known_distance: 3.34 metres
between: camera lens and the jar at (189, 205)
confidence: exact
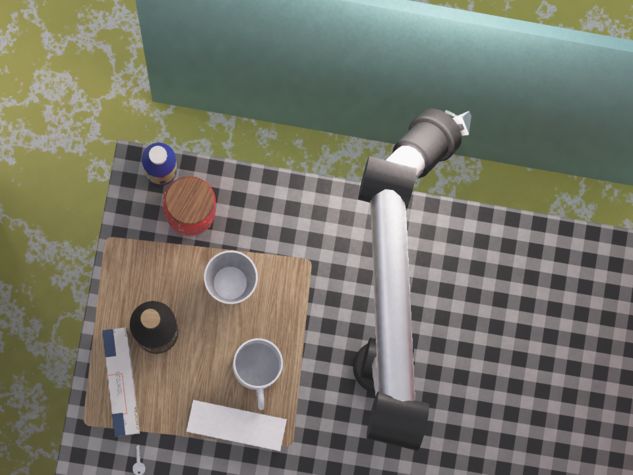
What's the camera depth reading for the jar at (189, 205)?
3.34 metres
